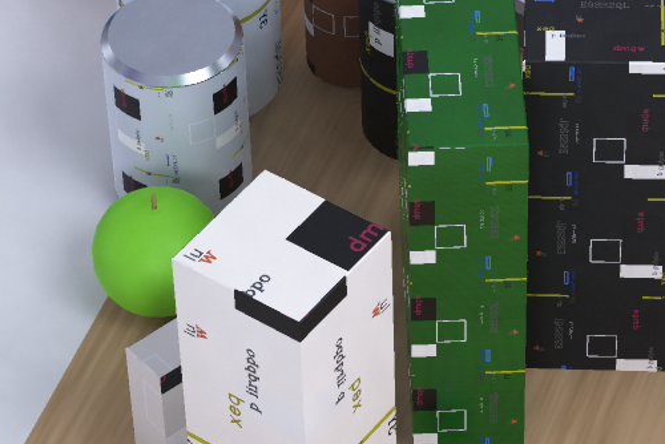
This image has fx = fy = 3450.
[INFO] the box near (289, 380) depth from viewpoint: 155 cm
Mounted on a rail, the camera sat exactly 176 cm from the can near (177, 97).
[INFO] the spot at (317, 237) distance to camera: 155 cm
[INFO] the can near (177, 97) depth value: 176 cm
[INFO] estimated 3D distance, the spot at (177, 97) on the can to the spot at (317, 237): 23 cm
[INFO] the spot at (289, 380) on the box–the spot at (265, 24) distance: 35 cm
